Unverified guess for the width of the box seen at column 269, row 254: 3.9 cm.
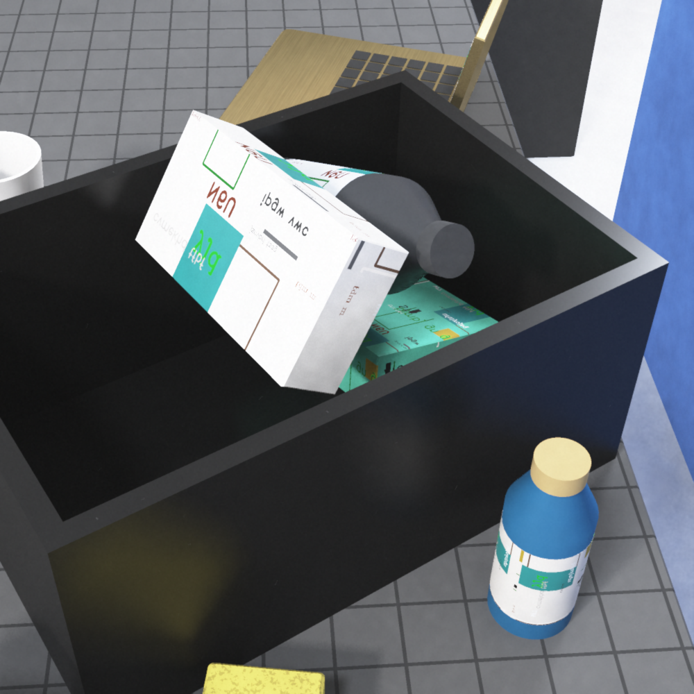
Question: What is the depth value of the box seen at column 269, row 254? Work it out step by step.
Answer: Real size ~ 9.7 cm
Endpoints: (214, 318), (315, 183)
Apparent size = sqrt((315 - 214)**2 + (318 - 183)**2) = 169 px
Focal length ~ 1130 px
Depth = focal length * real size / apparent size = 1130 * 9.7 / 169 = 64.9 cm
